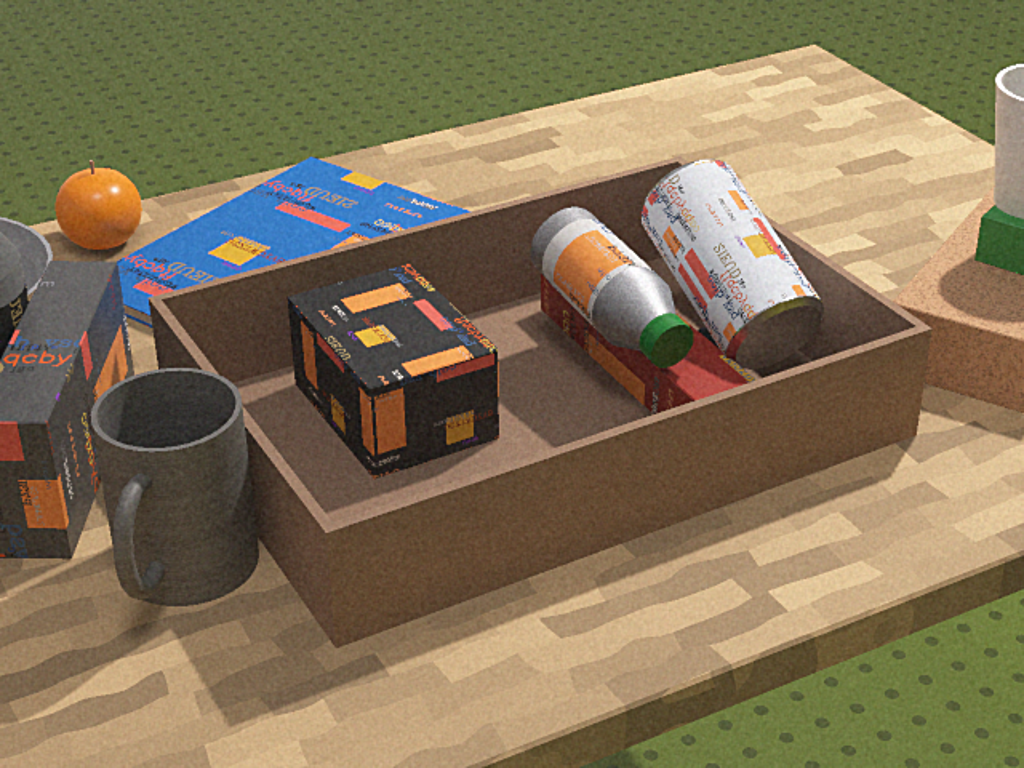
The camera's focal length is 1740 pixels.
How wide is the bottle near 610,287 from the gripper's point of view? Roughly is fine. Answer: about 0.05m
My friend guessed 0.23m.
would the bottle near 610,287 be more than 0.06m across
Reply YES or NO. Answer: NO
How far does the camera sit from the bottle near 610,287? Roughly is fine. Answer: about 1.03m
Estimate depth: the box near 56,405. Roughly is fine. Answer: about 0.92m
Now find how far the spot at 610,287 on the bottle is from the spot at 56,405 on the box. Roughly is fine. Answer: about 0.32m
